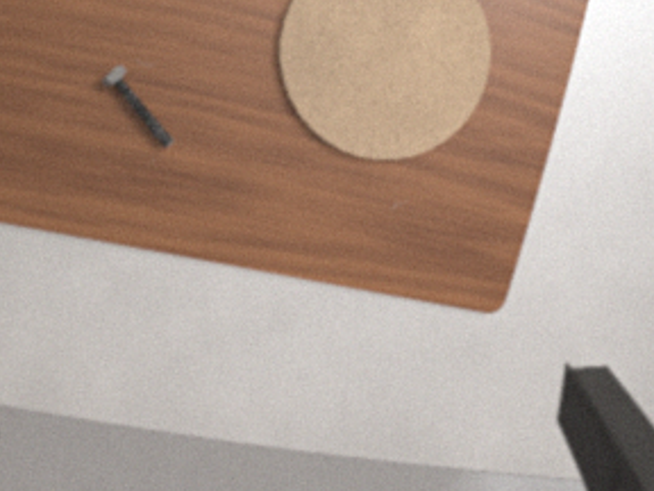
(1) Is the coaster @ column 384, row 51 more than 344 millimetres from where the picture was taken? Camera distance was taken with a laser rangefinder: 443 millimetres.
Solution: yes
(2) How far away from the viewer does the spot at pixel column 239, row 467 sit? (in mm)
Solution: 1633 millimetres
